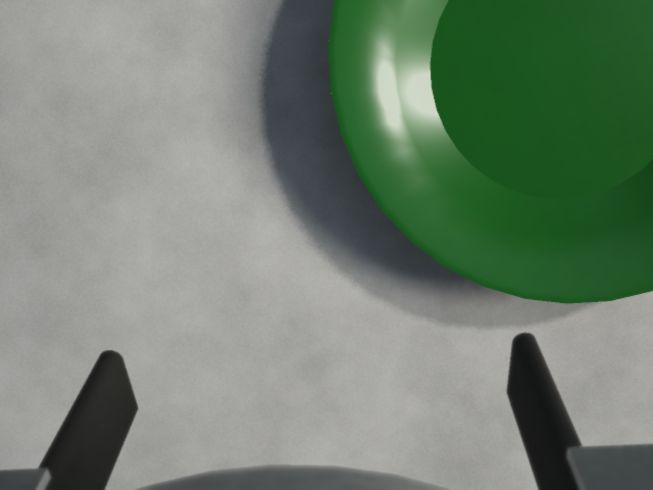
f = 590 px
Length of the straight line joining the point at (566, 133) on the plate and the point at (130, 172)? 7.5 inches.
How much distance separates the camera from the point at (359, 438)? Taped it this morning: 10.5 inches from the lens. 10.5 inches.
